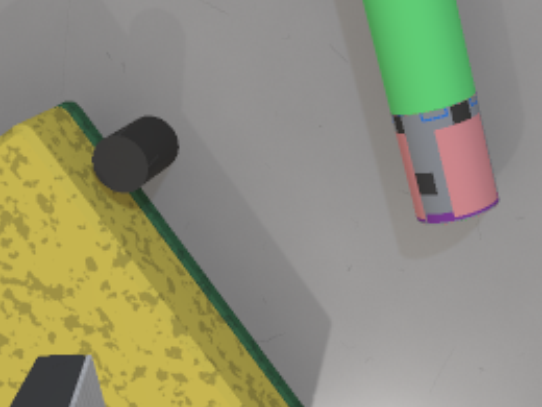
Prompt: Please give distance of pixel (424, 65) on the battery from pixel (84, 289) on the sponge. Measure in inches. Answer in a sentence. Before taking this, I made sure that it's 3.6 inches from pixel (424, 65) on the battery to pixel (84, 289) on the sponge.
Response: The vector from pixel (424, 65) on the battery to pixel (84, 289) on the sponge has a length of 3.6 inches.

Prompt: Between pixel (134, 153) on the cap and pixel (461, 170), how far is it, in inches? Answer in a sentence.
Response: As the crow flies, pixel (134, 153) on the cap to pixel (461, 170) is 2.8 inches.

